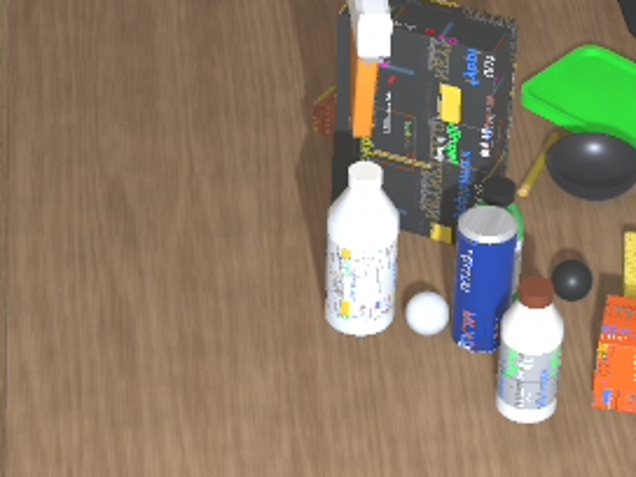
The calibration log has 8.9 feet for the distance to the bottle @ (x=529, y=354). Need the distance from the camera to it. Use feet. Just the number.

8.9

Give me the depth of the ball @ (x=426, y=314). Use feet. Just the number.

9.3

